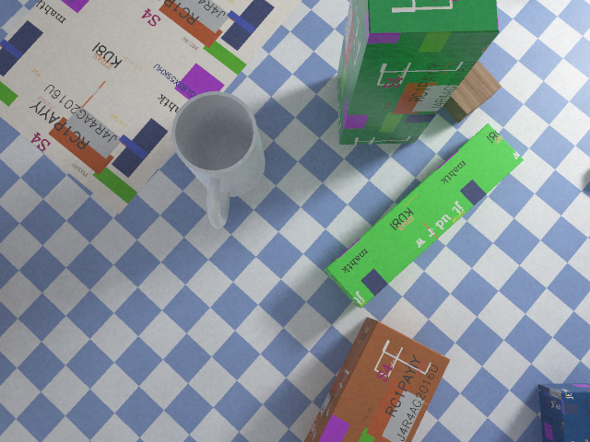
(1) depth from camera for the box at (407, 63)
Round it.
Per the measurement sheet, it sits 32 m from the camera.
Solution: I think there's been a mix-up: it looks like 32 cm, not 32 m.
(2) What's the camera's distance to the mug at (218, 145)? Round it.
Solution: 50 cm
